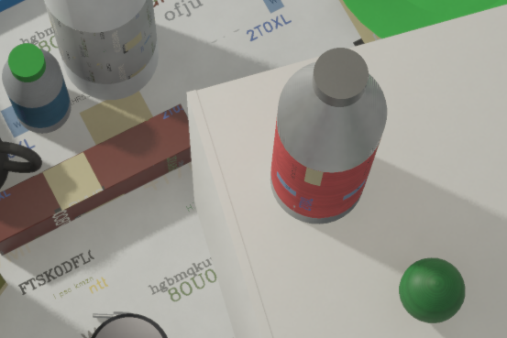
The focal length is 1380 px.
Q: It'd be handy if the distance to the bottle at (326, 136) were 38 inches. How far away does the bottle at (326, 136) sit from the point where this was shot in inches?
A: 30.8
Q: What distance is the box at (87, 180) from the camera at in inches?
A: 46.7
